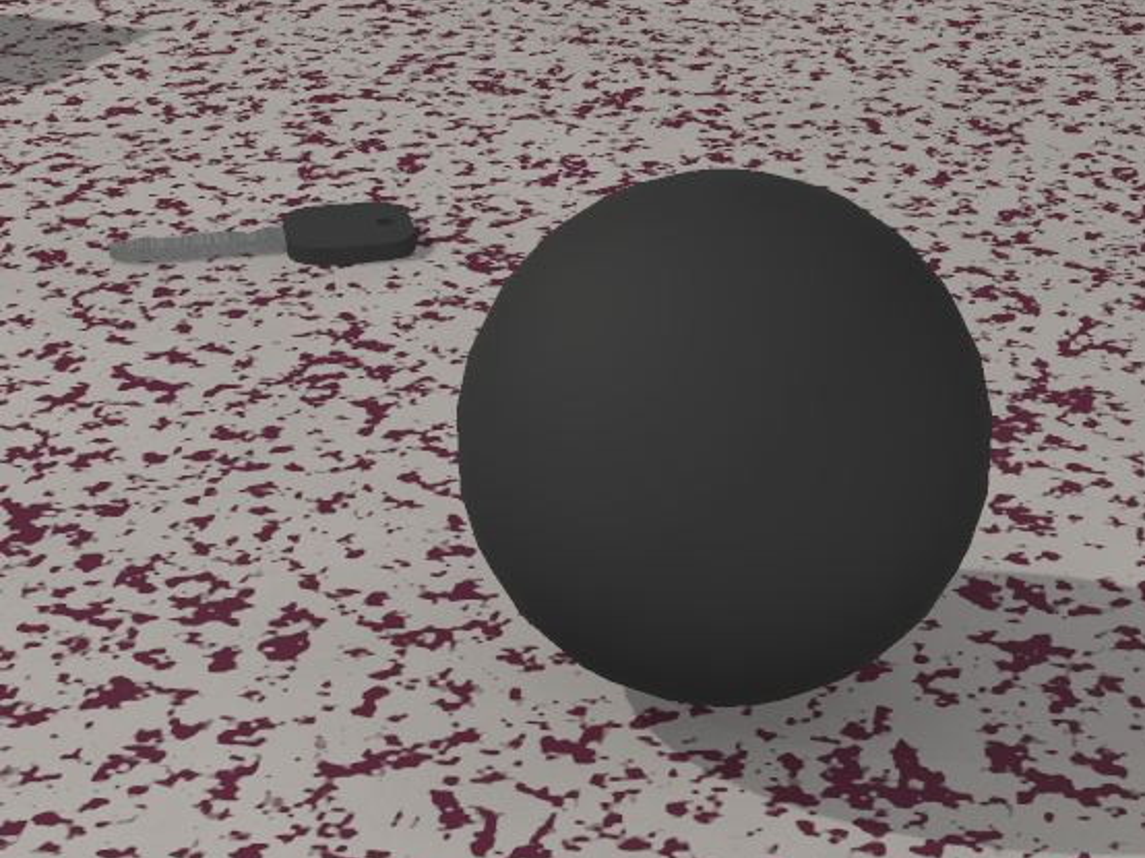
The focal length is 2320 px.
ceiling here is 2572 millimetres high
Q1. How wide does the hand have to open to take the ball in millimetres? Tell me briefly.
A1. 64 millimetres, roughly.

